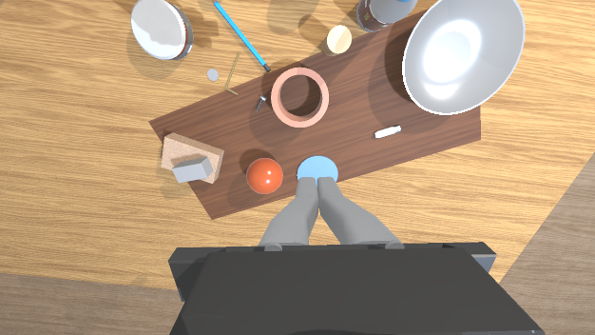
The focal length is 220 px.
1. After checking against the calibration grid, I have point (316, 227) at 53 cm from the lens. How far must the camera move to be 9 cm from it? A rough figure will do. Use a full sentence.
It works out to 44 cm.
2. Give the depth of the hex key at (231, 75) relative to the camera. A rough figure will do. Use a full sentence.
The hex key at (231, 75) is at a depth of 39 cm.
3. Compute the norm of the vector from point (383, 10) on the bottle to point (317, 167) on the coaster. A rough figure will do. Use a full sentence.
From point (383, 10) on the bottle to point (317, 167) on the coaster it is 28 cm.
